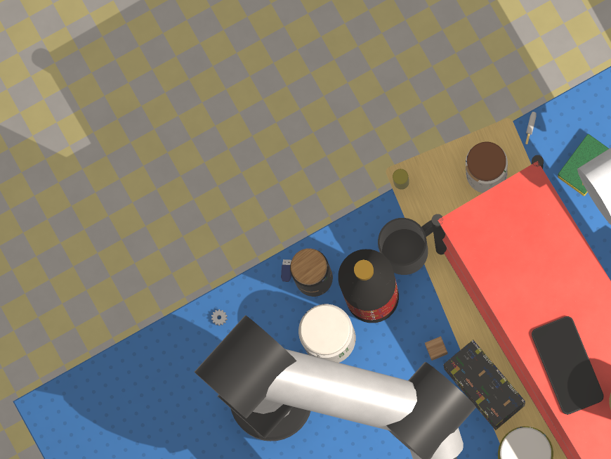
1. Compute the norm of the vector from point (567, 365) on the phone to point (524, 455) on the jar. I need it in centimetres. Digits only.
22
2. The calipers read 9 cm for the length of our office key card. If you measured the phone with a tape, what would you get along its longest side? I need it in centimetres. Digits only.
14
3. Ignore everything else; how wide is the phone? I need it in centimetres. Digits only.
7
